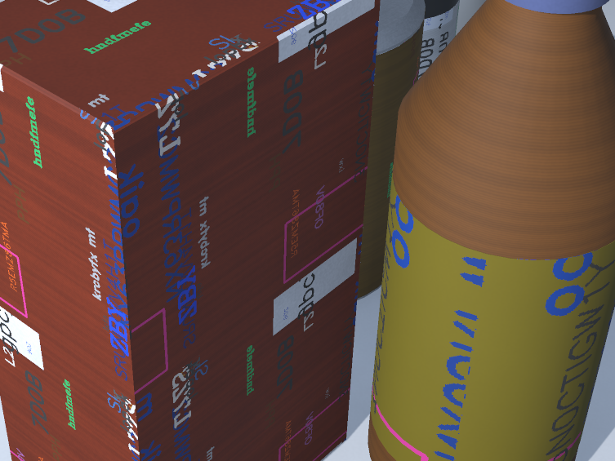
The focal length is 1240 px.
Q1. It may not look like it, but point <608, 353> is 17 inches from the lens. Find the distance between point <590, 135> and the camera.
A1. 11.6 inches

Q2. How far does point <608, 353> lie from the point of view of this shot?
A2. 17 inches

